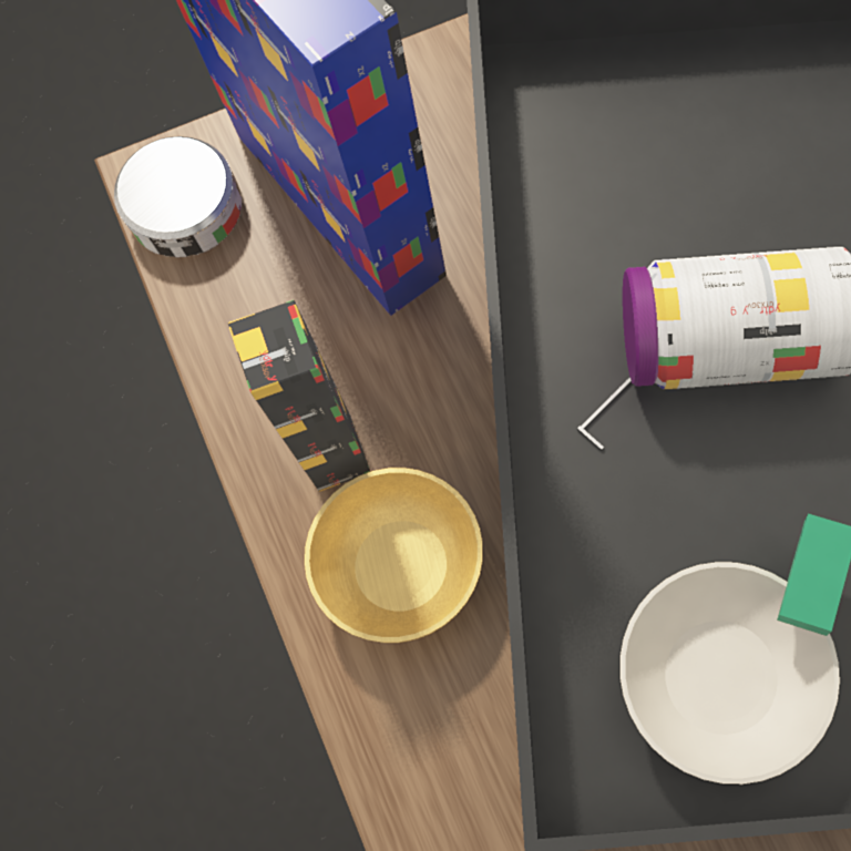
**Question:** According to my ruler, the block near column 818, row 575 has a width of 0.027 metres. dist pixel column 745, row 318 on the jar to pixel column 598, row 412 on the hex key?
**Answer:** I get 0.106 metres.

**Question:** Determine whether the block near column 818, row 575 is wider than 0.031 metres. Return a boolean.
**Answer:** false

